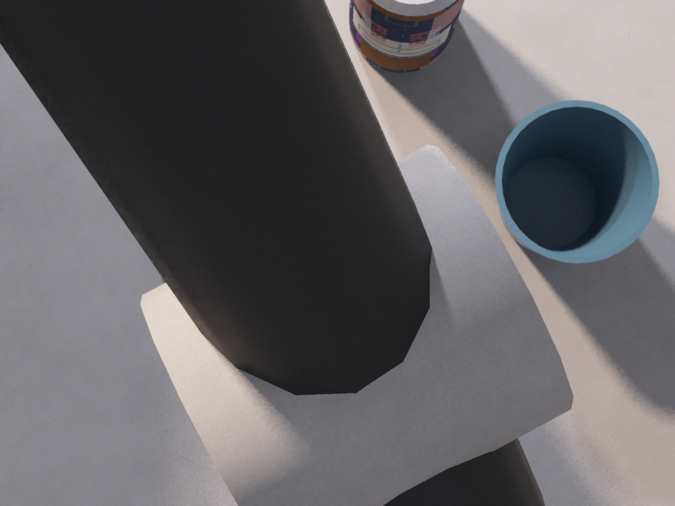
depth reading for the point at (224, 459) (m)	0.357
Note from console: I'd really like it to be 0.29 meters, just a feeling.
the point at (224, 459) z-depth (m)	0.357
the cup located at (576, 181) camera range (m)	0.777
